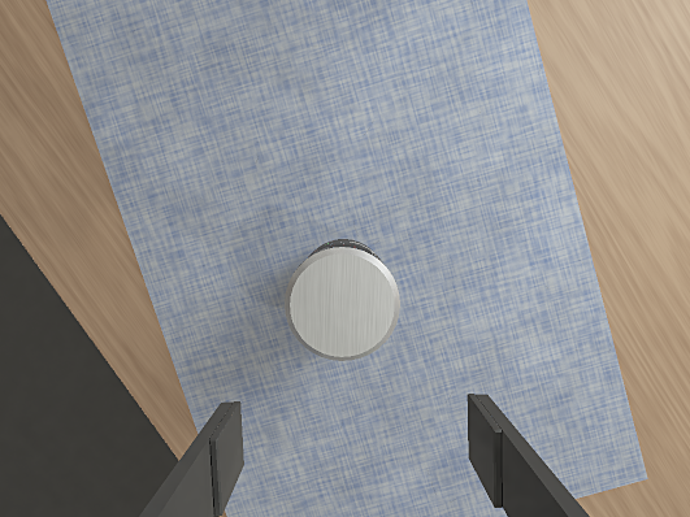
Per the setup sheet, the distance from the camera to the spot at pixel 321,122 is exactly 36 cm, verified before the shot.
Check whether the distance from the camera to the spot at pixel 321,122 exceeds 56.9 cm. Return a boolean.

false

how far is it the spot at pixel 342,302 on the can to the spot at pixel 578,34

about 30.5 cm

